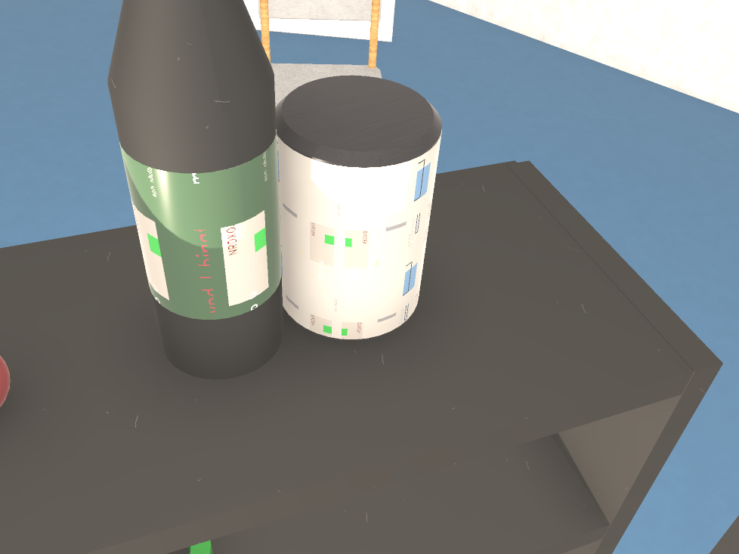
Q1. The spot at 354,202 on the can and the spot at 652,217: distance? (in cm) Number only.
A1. 273.7

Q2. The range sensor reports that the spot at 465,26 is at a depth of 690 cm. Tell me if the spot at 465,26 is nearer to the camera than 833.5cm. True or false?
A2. true

